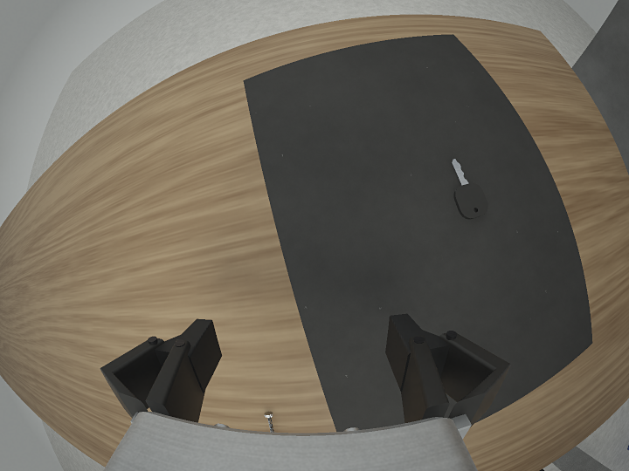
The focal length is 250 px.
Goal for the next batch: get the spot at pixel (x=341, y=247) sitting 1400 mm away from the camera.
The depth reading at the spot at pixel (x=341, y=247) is 183 mm.
